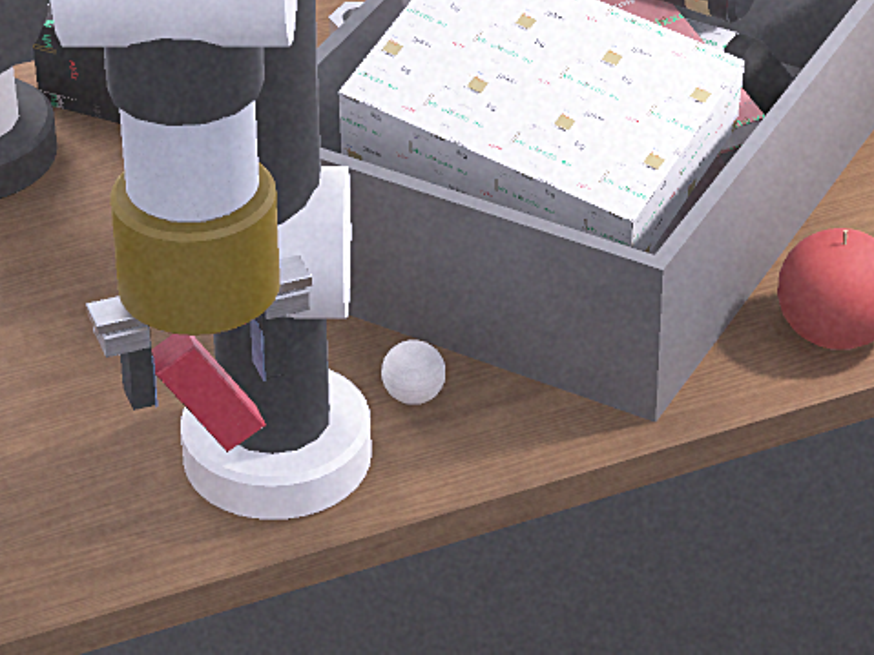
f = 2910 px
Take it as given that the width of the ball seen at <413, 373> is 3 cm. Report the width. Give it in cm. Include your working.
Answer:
Actual size = 3.0 cm (from the question)
Answer: 3.0 cm
